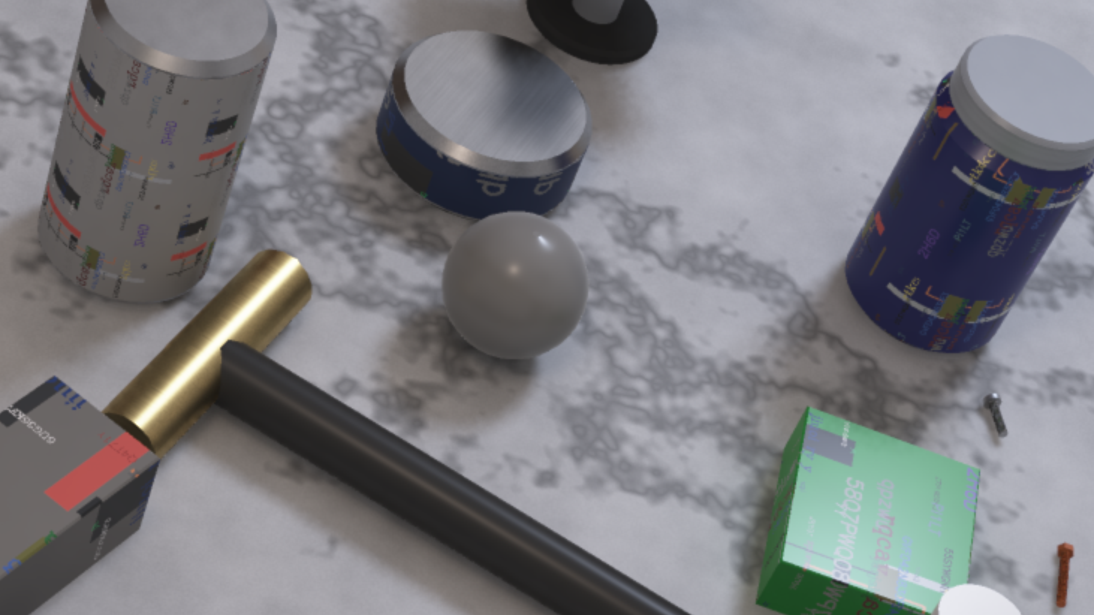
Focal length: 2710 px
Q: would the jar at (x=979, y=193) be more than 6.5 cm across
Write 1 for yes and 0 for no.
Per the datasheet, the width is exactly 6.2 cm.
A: 0
